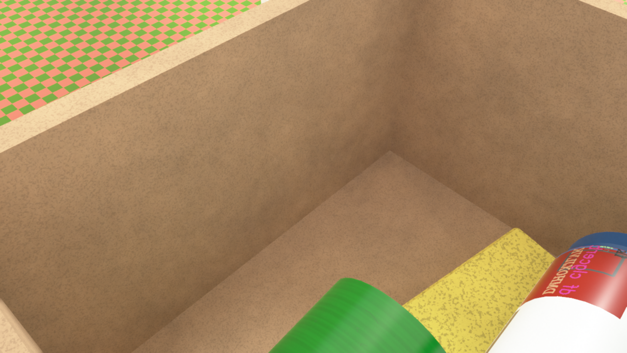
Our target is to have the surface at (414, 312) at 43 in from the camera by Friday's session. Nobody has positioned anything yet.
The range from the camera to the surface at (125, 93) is 8 in.
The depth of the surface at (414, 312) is 11 in.
